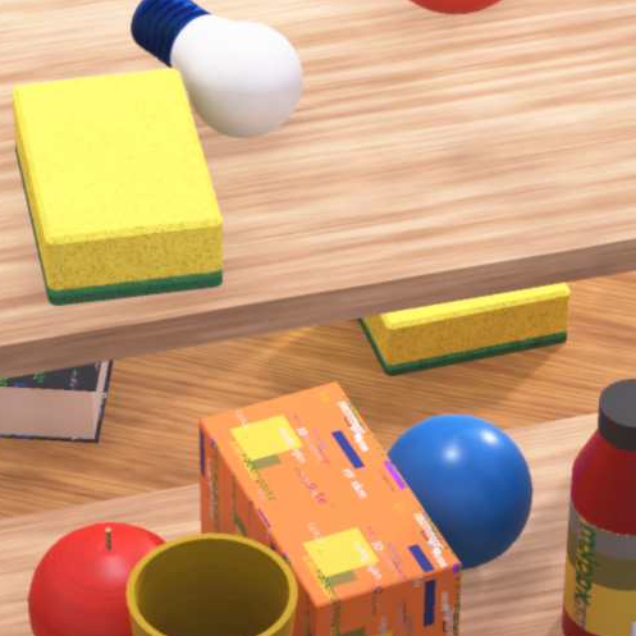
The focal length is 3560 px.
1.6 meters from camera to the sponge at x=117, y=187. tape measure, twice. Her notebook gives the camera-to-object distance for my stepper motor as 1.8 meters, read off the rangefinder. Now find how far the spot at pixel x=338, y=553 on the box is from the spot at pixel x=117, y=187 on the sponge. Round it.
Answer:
0.3 meters
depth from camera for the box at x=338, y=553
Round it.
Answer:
1.9 meters
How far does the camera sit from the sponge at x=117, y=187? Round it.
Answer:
1.6 meters
